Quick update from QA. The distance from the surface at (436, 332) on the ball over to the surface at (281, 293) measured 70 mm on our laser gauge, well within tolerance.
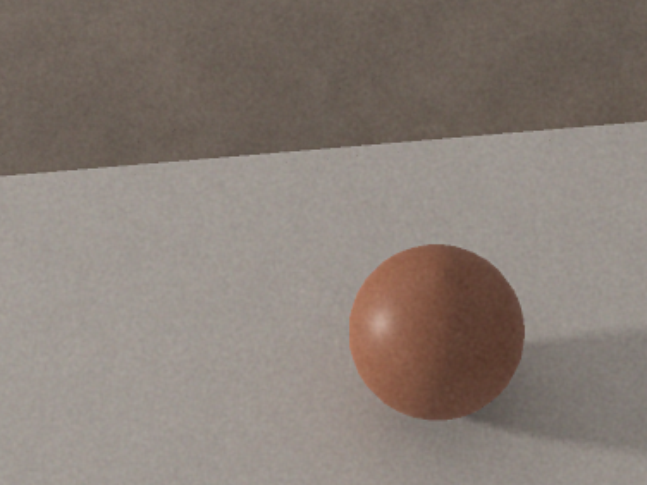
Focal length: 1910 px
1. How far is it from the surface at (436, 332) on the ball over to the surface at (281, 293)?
70 mm.
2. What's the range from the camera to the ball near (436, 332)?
~447 mm.
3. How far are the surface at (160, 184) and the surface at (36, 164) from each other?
~538 mm.
